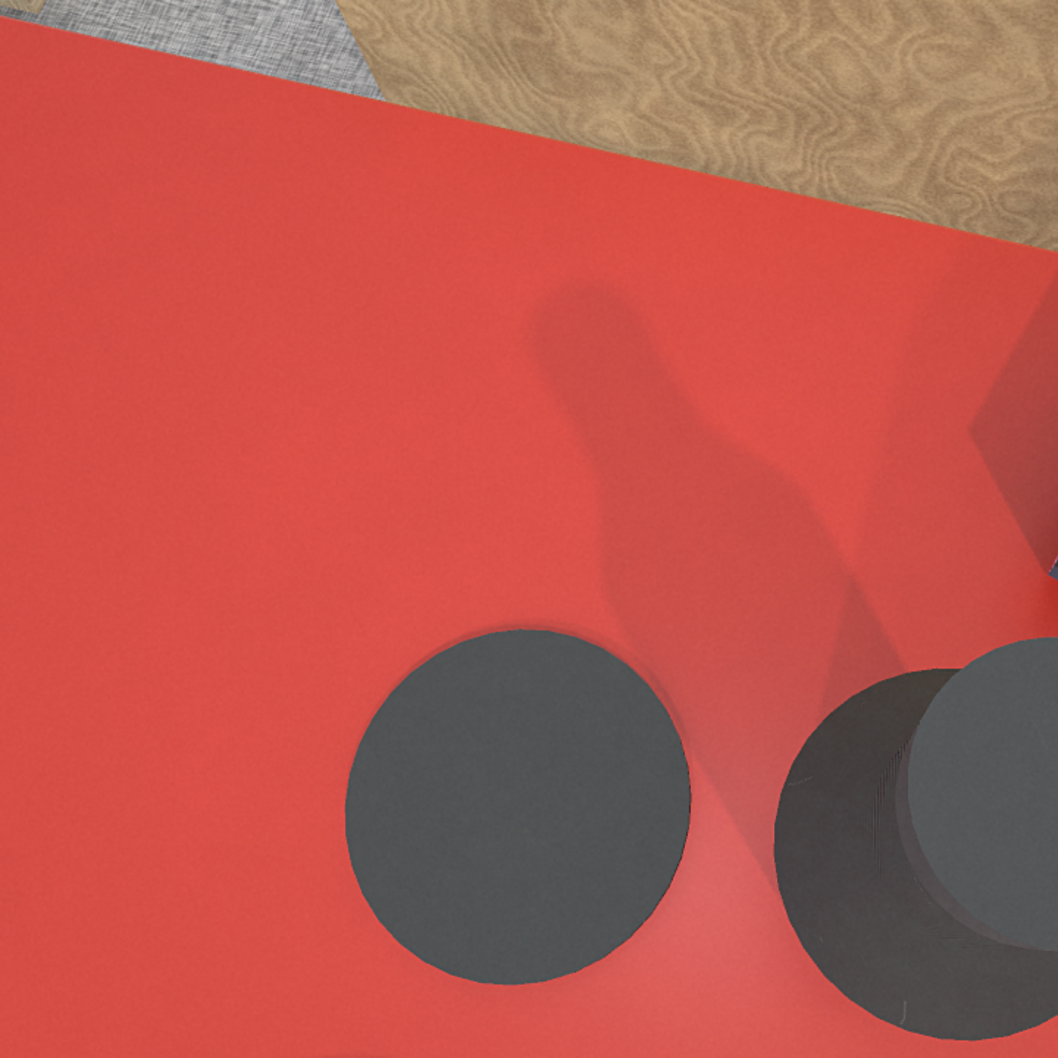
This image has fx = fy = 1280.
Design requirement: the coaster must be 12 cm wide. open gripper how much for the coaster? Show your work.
Distance from the camera ≈ 35.2 cm
Edge pixels: (360, 885), (675, 728)
Size in pixels = √((675 - 360)² + (885 - 728)²) = 352 px
Real size = distance from the camera × size in pixels / focal length = 35.2 × 352 / 1280 = 9.7 cm
